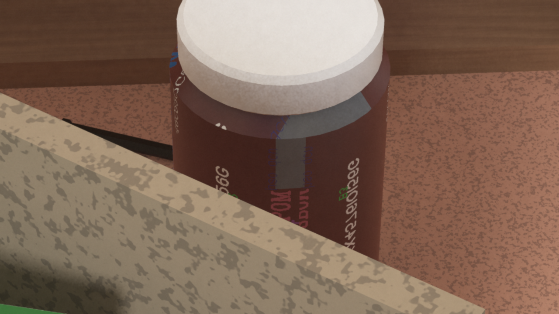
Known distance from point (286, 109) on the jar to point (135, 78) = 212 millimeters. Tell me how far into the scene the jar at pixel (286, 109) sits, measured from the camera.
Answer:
659 millimeters
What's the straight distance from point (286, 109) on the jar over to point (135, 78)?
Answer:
212 millimeters
